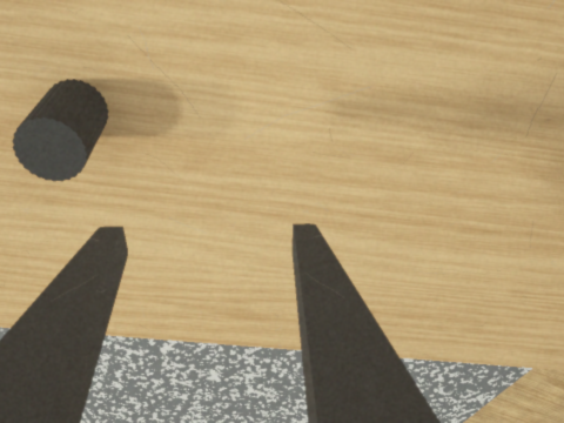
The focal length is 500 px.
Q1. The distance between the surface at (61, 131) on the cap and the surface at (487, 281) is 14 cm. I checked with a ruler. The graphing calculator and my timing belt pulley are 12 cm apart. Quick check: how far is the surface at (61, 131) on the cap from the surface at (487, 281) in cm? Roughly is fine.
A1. 14 cm

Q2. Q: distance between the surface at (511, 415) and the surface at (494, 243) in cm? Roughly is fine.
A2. ~138 cm

